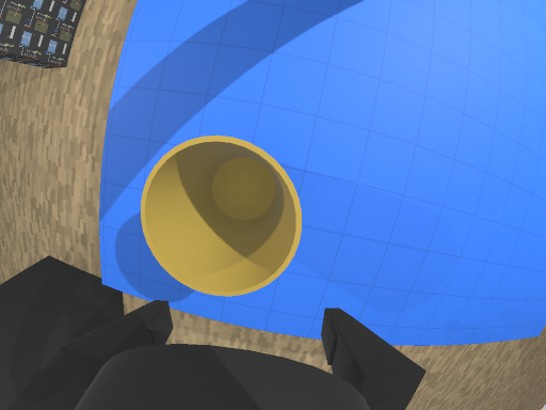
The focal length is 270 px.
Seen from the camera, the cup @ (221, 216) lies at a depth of 9.2 inches.
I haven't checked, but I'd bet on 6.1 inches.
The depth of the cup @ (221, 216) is 9.2 inches.
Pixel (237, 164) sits 9 inches from the camera.
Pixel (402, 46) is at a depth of 7.9 inches.
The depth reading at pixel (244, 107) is 8.7 inches.
